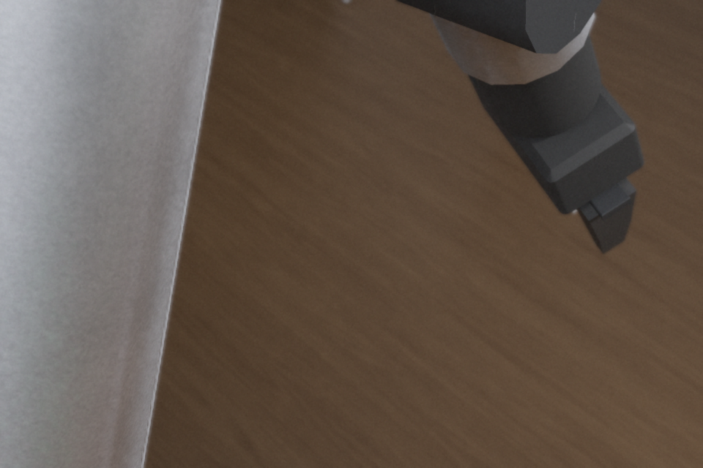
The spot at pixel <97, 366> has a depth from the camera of 23.3 centimeters.
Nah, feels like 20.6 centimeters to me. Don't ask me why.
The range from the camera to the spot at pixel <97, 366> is 23.3 centimeters.
